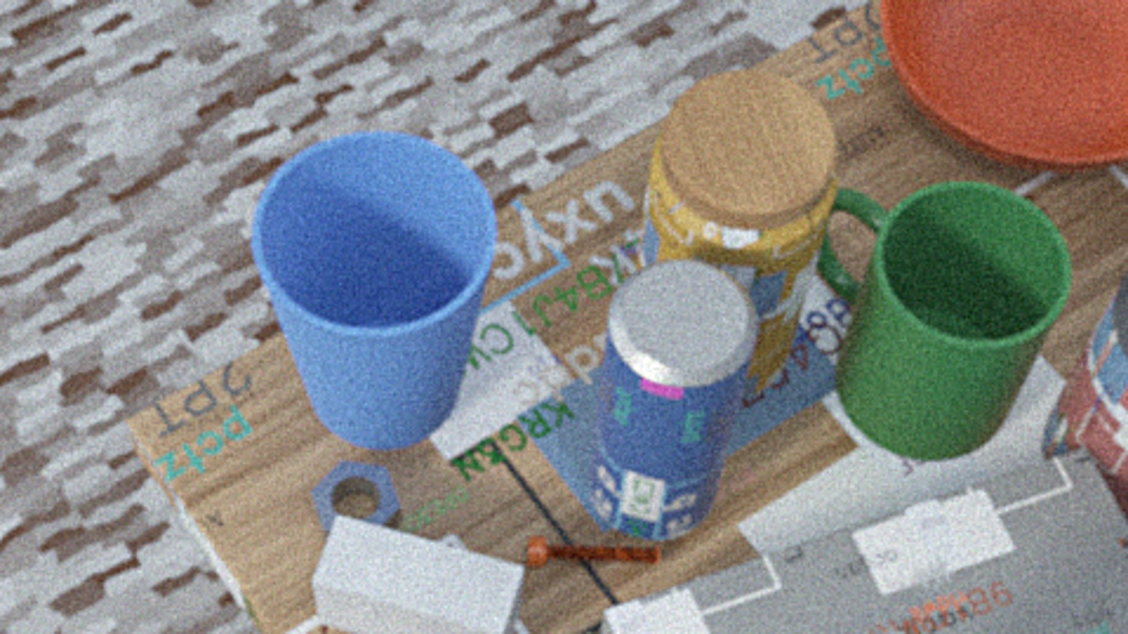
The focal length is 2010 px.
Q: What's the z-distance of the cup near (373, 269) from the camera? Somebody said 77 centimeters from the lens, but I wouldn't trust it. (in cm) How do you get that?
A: True size ≈ 8.6 cm
Opposite edges: (284, 326), (493, 242)
Size in pixels = √((493 − 284)² + (326 − 242)²) = 225 px
Depth = focal length × true size ÷ size in pixels = 2010 × 8.6 ÷ 225 = 76.8 cm
